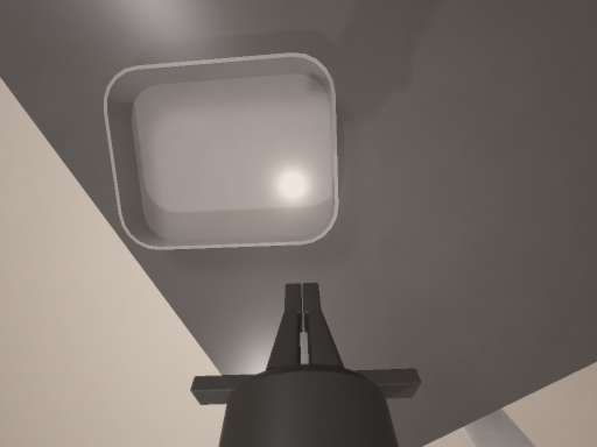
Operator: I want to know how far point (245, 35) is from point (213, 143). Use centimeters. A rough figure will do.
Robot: That's roughly 12 cm.
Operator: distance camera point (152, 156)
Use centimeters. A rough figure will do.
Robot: The depth is 27 cm.
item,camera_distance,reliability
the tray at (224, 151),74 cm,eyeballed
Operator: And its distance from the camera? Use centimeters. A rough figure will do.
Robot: It's about 27 cm away.
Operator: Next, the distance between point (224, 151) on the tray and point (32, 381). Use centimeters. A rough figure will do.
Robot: Estimated: 194 cm.
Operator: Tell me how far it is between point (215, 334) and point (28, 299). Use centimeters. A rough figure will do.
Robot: Roughly 160 cm.
